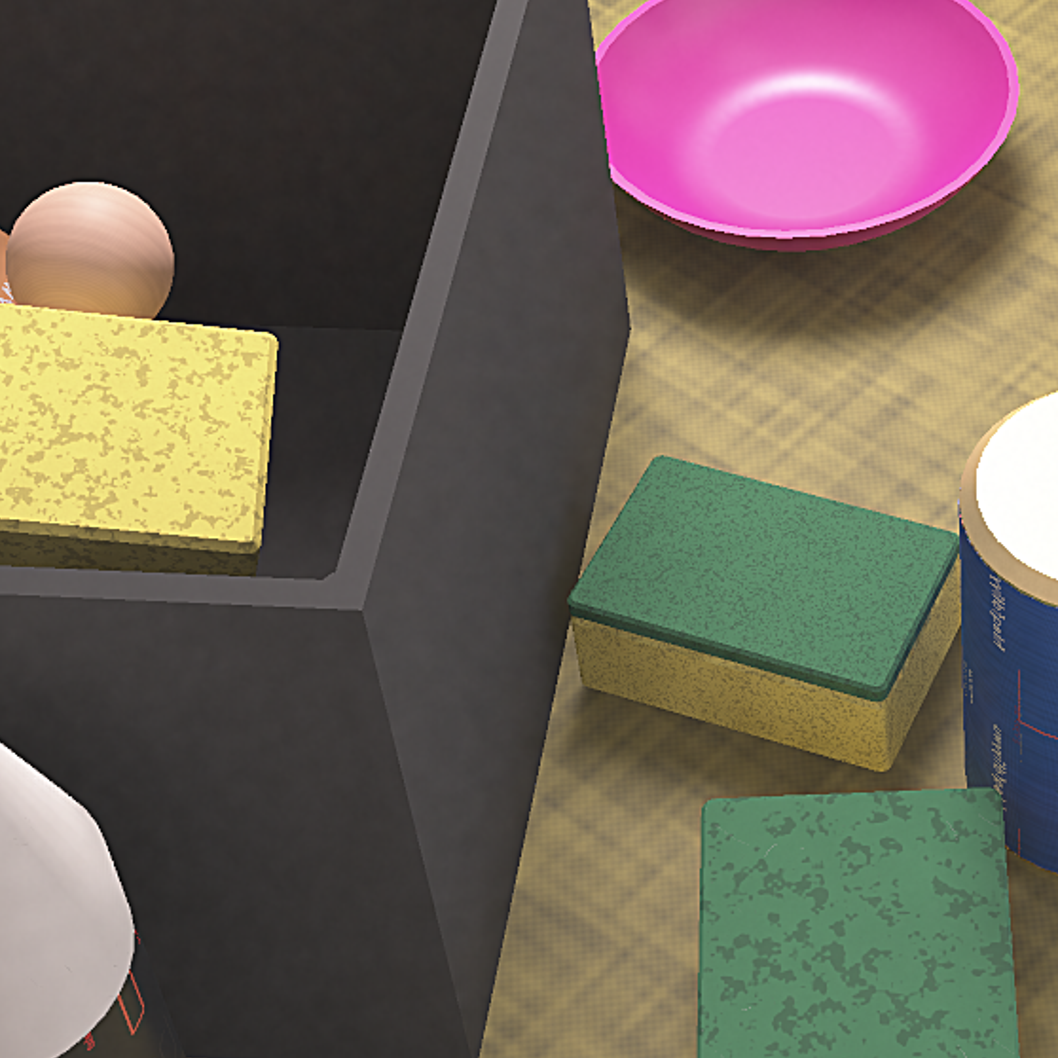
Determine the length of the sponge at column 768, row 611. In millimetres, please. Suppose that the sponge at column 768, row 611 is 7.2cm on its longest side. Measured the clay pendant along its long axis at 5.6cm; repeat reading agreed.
72 millimetres

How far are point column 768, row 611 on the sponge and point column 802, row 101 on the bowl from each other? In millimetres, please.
around 185 millimetres

